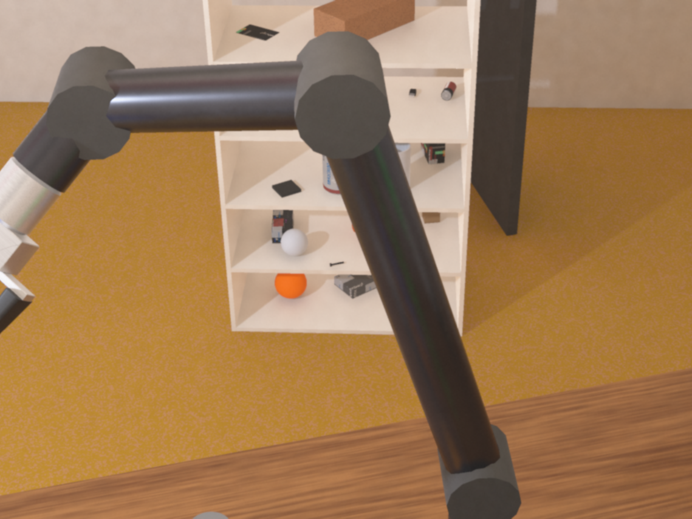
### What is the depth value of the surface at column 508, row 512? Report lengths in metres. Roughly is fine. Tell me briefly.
Close to 1 metre.

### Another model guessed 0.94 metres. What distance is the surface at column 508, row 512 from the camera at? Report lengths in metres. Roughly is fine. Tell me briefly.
It's about 1 metre away.

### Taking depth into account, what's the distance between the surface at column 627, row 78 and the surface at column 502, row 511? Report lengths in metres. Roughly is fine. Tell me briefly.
I'd say 3.05 metres.

